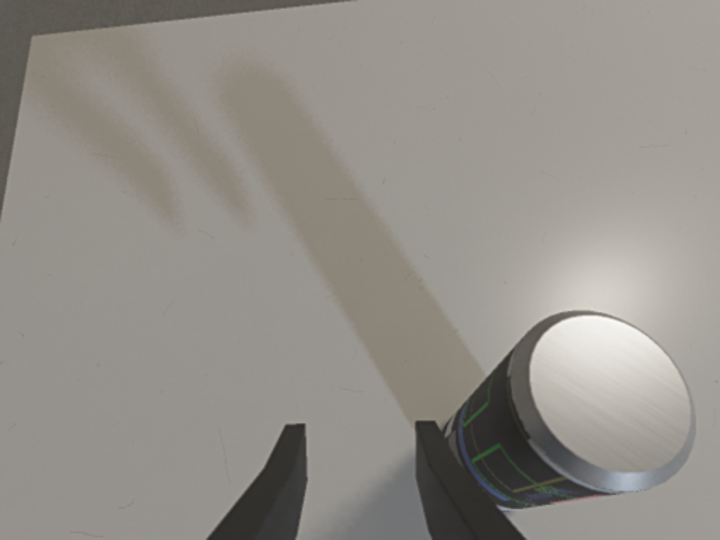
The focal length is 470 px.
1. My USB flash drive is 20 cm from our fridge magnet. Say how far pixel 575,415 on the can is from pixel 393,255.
19.2 cm
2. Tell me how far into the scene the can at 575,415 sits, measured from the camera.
13 cm
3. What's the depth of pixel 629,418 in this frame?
13 cm
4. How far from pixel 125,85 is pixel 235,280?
21.4 cm
